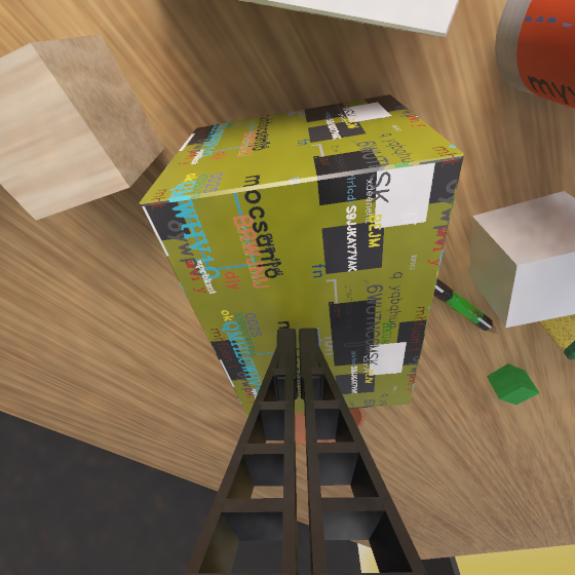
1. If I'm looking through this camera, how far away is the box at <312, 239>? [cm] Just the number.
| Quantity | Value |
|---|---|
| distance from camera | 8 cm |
8
